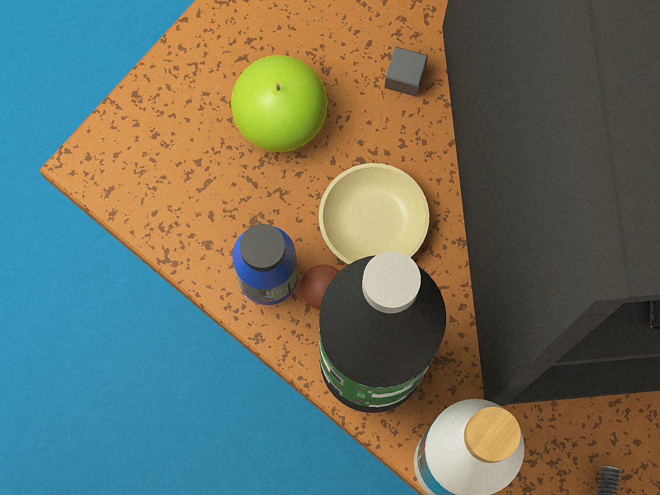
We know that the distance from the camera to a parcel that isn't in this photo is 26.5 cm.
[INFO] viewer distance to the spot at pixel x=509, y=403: 101.2 cm
